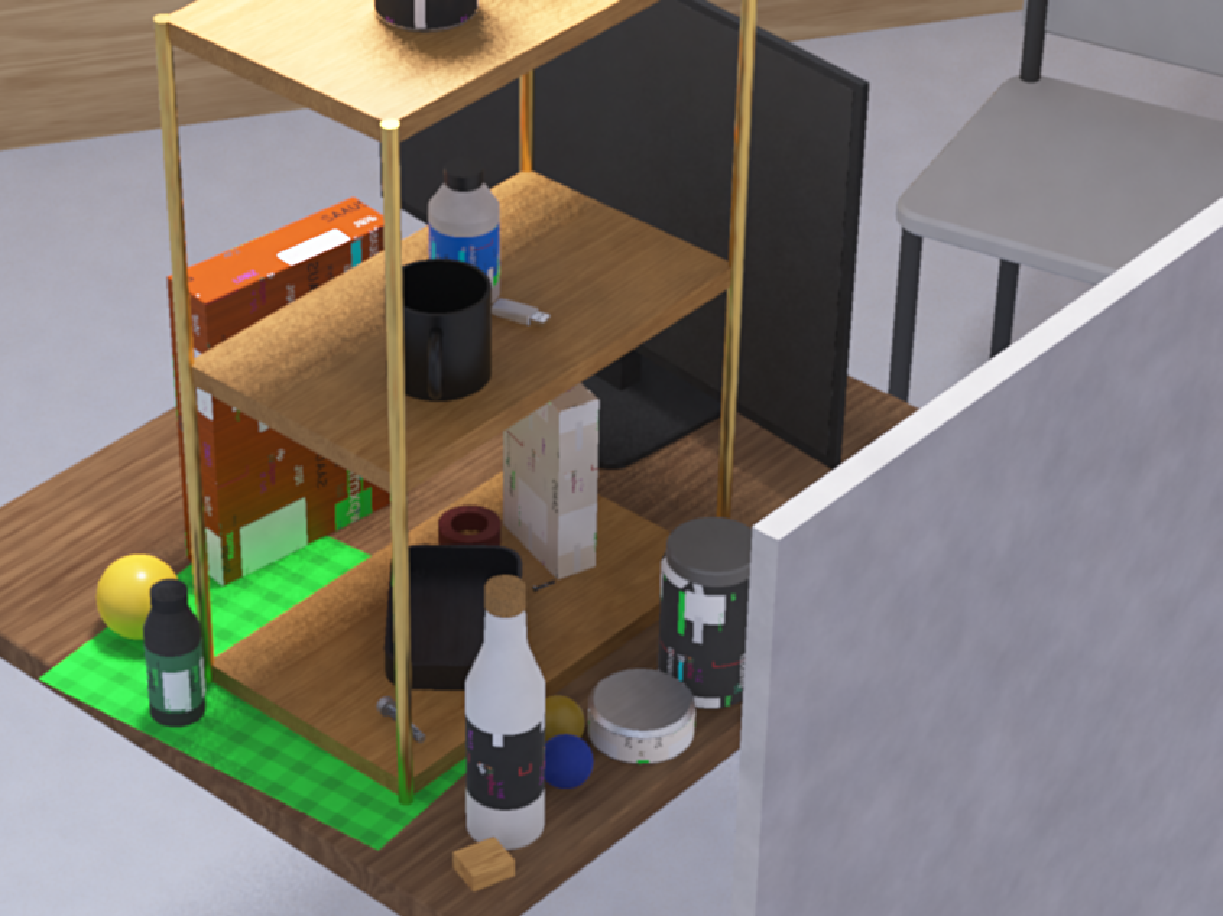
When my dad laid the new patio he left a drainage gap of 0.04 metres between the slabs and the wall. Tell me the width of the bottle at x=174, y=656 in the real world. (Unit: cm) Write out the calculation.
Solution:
Depth ≈ 261.4 cm
Edge pixels: (144, 655), (201, 651)
Span in pixels = √((201 − 144)² + (655 − 651)²) = 57 px
Focal length ≈ 3310 px
Real span = depth × span in pixels ÷ focal length = 261.4 × 57 ÷ 3310 = 4.5 cm
